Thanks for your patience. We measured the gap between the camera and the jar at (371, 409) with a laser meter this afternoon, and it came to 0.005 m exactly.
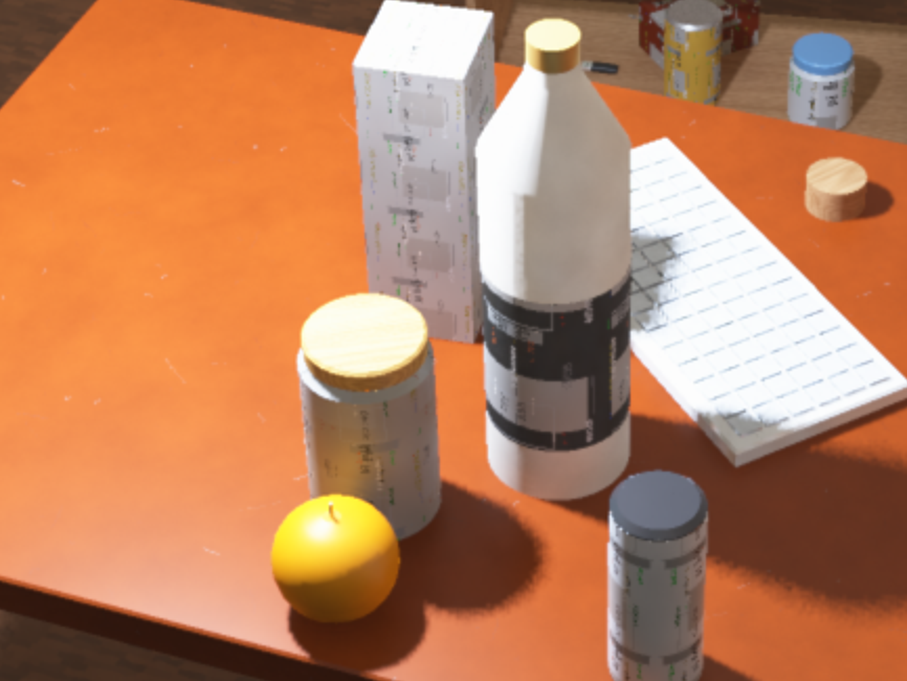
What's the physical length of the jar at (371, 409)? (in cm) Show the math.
0.005 m can't be right, so I'll go by the picture.
Depth ≈ 157.1 cm
Opposite edges: (362, 296), (373, 505)
Size in pixels = √((373 − 362)² + (505 − 296)²) = 209 px
Focal length ≈ 2690 px
True size = depth × size in pixels / focal length = 157.1 × 209 / 2690 = 12.2 cm
